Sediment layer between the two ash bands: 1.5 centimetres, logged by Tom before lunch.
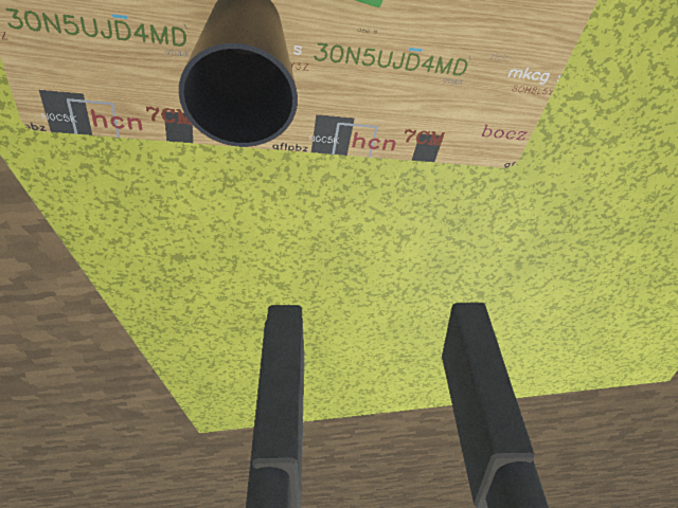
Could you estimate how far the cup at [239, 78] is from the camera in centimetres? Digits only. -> 37.2
